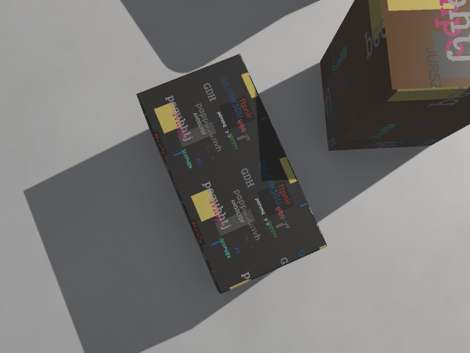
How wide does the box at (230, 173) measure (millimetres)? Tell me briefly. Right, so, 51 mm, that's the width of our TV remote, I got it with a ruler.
It's about 66 mm across.
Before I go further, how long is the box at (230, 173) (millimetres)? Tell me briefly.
Approximately 122 mm.
